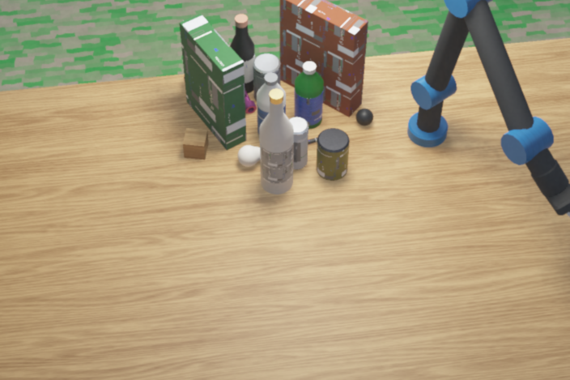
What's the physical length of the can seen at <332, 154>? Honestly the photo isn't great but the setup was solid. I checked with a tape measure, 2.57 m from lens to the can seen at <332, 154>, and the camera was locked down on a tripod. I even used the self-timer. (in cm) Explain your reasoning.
Distance = 257.0 cm (given)
Edges: (331, 180), (333, 128)
Span in the image = √((333 − 331)² + (180 − 128)²) = 52 px
Focal length ≈ 1130 px
Real span = distance × span in the image ÷ focal length = 257.0 × 52 ÷ 1130 = 11.8 cm
